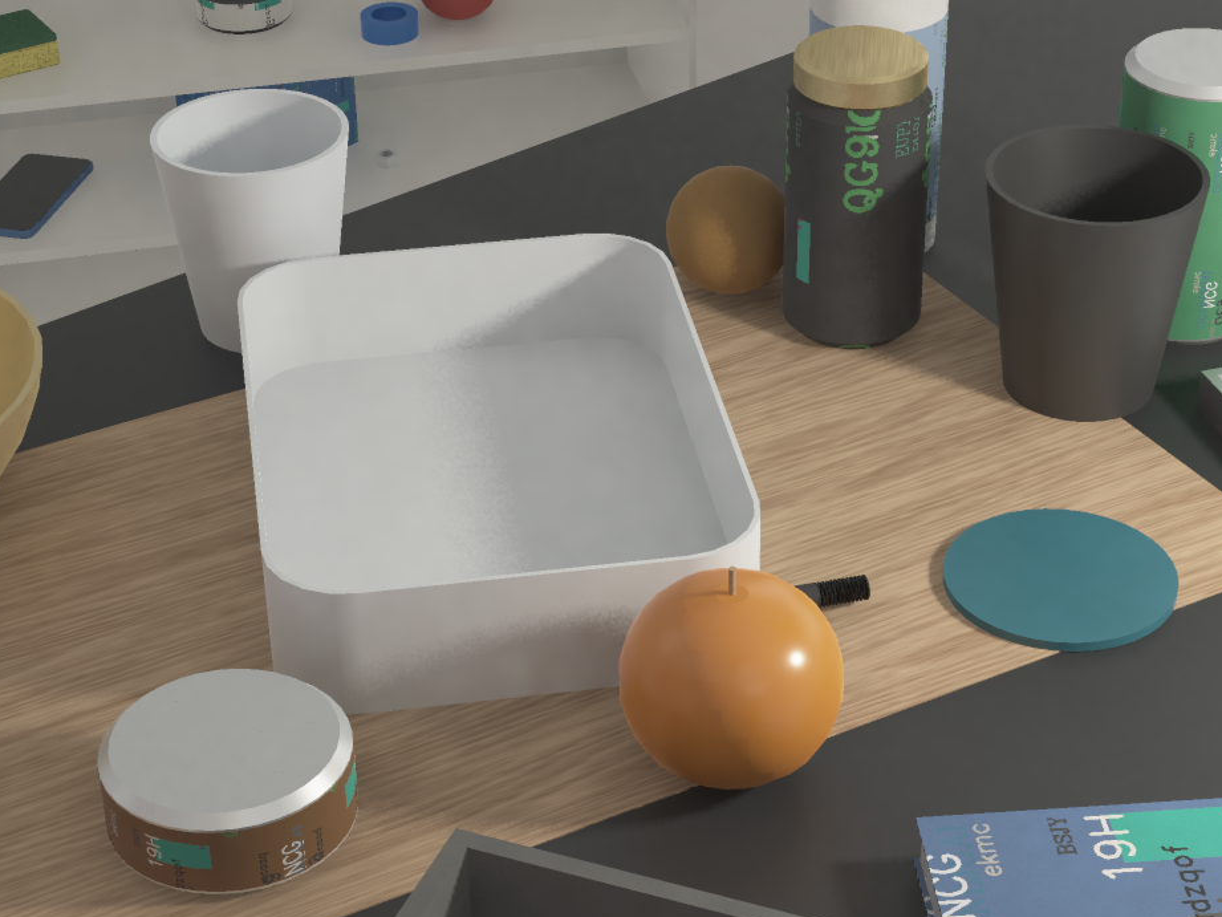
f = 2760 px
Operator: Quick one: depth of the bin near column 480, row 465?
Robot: Its depth is about 111.6 centimetres.
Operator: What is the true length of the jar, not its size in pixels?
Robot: About 13.6 centimetres, I think.
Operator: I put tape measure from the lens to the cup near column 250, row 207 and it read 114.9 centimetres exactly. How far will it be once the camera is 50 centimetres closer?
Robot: It works out to 64.9 centimetres.
